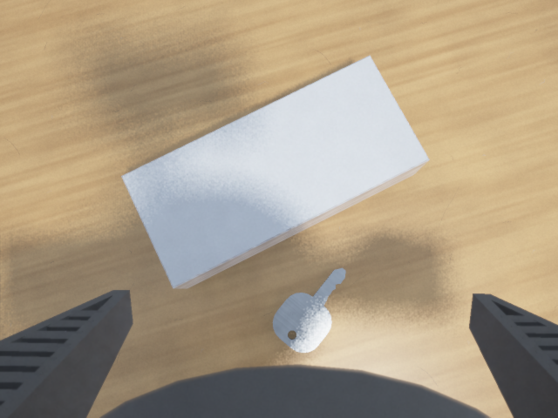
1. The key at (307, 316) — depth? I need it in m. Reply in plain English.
Close to 0.226 m.
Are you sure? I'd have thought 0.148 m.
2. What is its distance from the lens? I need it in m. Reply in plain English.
Maybe 0.226 m.
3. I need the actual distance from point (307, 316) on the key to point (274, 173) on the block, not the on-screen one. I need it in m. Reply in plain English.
Somewhere around 0.066 m.
